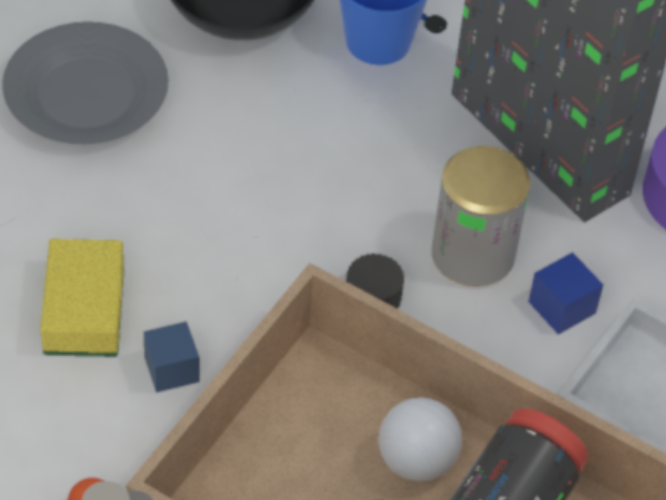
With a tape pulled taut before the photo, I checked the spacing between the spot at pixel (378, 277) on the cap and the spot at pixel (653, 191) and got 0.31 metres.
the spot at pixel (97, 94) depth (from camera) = 2.17 metres
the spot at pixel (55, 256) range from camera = 1.98 metres
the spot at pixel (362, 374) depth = 1.96 metres
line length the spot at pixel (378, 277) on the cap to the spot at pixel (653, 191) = 0.31 metres
